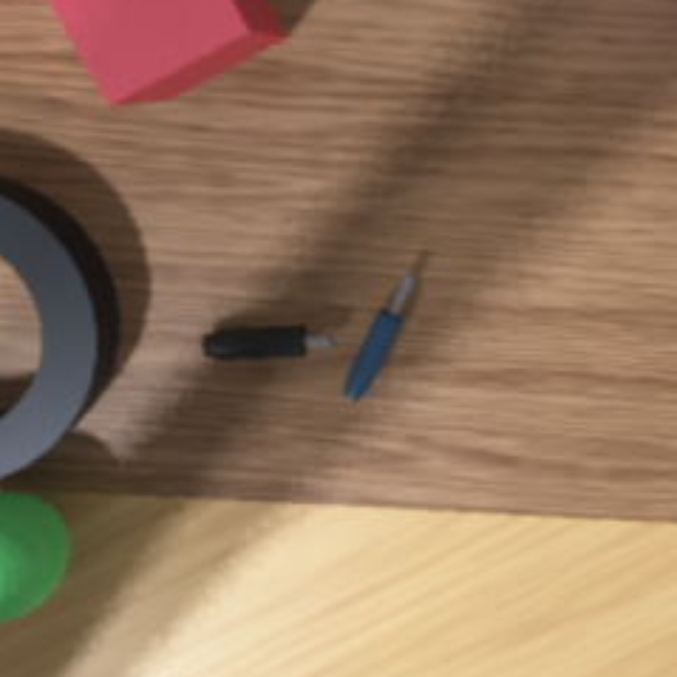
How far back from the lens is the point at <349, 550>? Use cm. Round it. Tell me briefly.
That's 42 cm.

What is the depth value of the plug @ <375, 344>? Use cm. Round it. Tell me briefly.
Roughly 38 cm.

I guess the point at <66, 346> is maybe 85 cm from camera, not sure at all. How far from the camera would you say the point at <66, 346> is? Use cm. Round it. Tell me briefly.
I'd estimate 38 cm.

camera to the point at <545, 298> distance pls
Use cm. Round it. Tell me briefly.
Somewhere near 38 cm.

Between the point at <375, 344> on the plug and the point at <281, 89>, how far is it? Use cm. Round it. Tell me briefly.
The distance is about 10 cm.

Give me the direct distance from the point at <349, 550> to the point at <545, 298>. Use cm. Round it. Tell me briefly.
Estimated: 13 cm.

